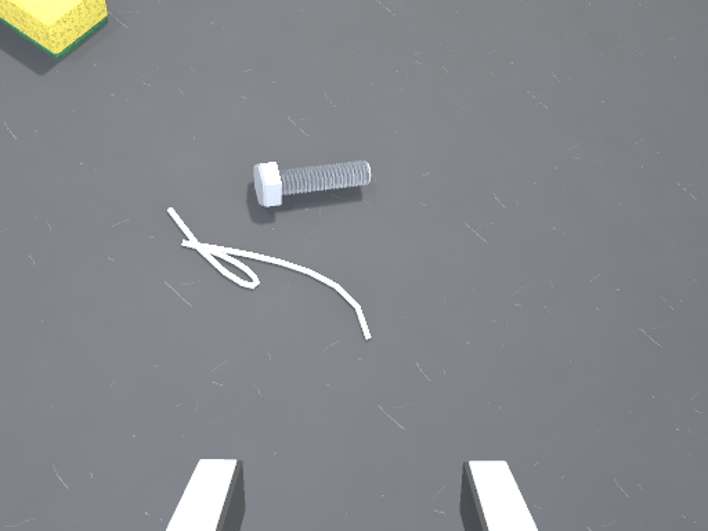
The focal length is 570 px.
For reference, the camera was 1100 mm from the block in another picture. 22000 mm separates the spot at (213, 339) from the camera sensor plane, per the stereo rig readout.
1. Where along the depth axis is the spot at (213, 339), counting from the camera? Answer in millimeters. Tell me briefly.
About 389 mm, going by the photo. Is 22000 mm a typo?
